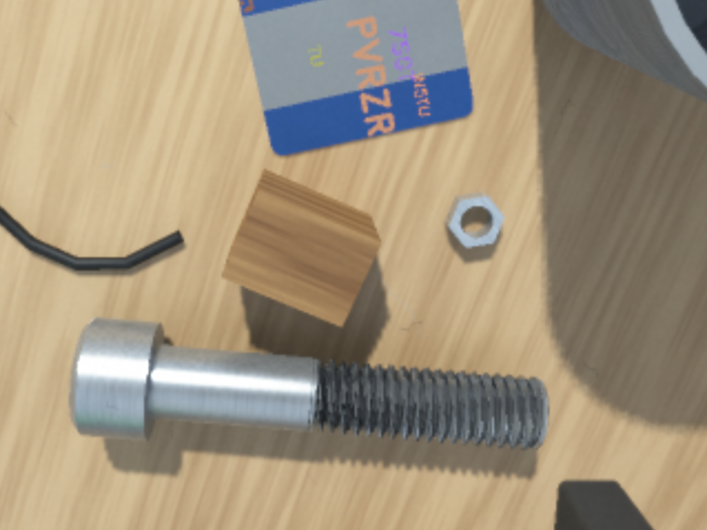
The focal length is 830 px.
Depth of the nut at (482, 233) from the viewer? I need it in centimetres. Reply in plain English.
Somewhere near 22.2cm.
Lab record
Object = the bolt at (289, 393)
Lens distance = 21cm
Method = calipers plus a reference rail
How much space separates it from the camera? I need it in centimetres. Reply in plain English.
That's given as 21cm.
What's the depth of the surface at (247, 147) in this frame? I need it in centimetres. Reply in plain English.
The camera is 21.7cm from the surface at (247, 147).
